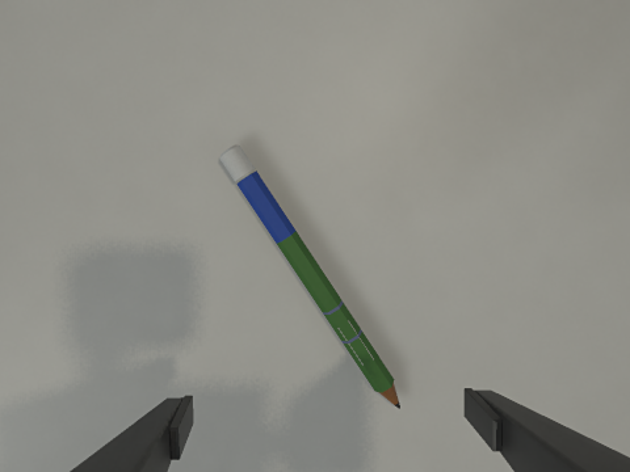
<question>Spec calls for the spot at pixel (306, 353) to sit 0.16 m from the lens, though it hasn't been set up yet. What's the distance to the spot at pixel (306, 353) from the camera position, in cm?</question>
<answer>18.6 cm</answer>
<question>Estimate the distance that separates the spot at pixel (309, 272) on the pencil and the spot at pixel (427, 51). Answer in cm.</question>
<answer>9.6 cm</answer>
